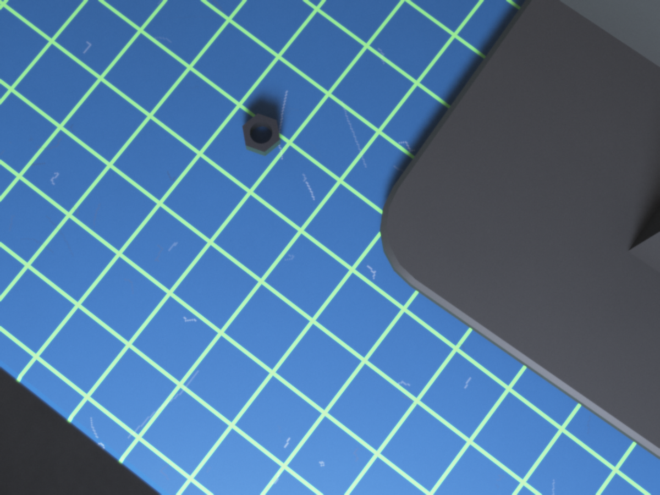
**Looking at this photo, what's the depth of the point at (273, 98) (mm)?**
457 mm

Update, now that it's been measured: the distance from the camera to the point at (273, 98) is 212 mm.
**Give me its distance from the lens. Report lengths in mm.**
212 mm

